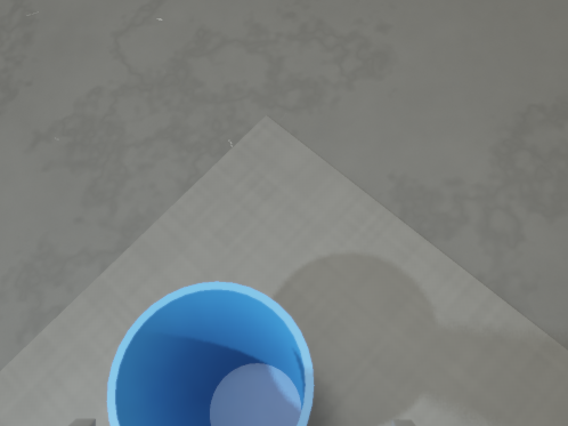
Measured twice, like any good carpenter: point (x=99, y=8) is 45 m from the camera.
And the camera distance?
About 44.6 cm, going by the photo. Is 45 m a typo?

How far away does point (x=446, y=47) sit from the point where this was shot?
The camera is 39.8 cm from point (x=446, y=47).

